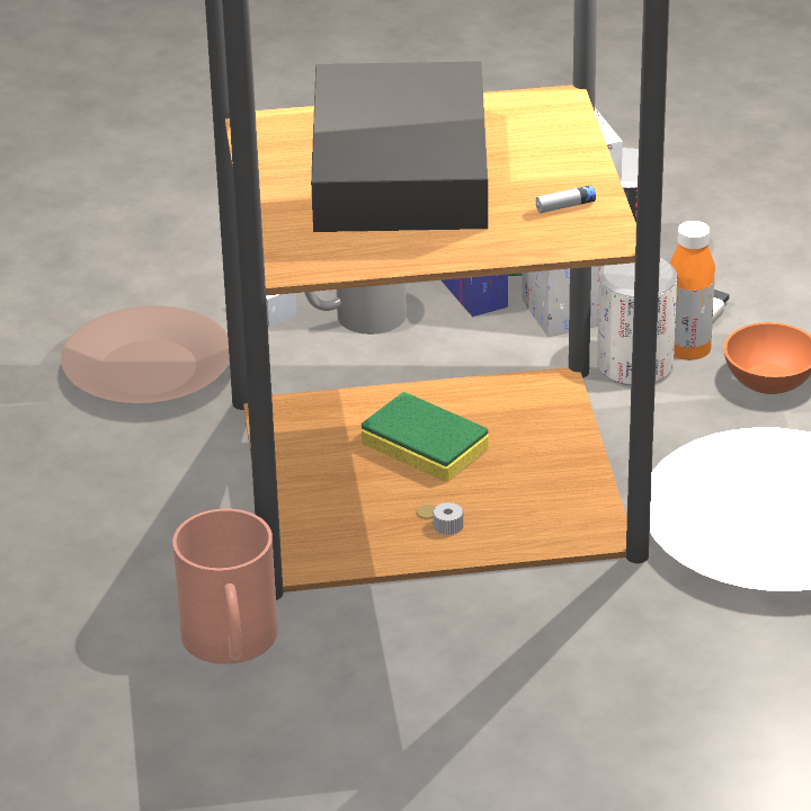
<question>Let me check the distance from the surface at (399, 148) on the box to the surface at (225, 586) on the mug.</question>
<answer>0.39 m</answer>
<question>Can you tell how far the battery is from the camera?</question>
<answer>2.42 m</answer>
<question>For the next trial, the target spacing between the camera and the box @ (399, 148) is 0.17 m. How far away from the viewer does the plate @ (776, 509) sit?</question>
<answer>2.61 m</answer>
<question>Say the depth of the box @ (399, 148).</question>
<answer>2.42 m</answer>
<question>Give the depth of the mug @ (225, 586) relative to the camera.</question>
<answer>2.39 m</answer>
